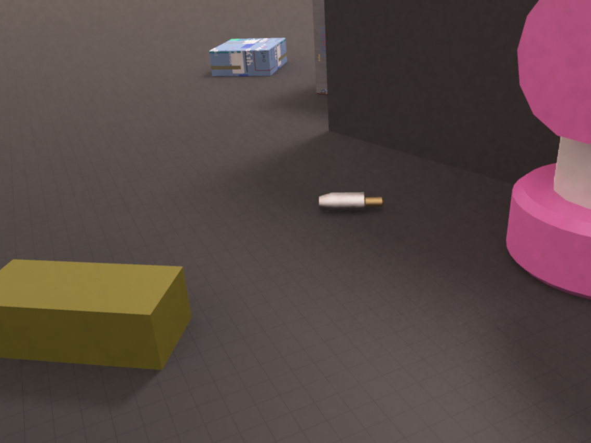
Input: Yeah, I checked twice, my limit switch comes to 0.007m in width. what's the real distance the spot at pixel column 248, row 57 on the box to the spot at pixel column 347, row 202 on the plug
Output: Estimated: 0.395m.
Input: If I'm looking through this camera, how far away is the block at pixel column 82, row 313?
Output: Close to 0.209m.
